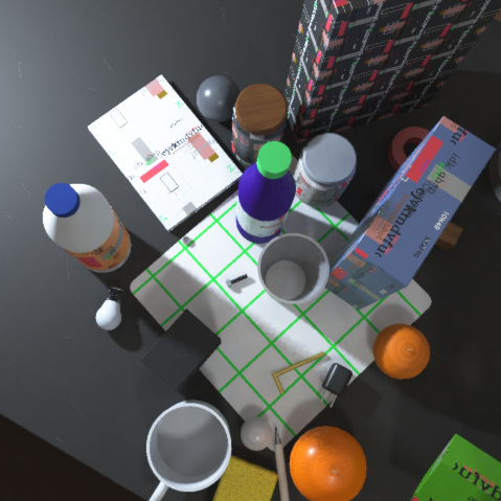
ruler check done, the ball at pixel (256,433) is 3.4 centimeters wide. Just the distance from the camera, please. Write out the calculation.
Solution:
Physical size: about 3.4 cm (your figure)
Opposite edges: (241, 434), (271, 434)
Apparent size = 271 - 241 = 30 px
Focal length: about 620 px
Distance = focal length * physical size / apparent size = 620 * 3.4 / 30 = 70.3 cm
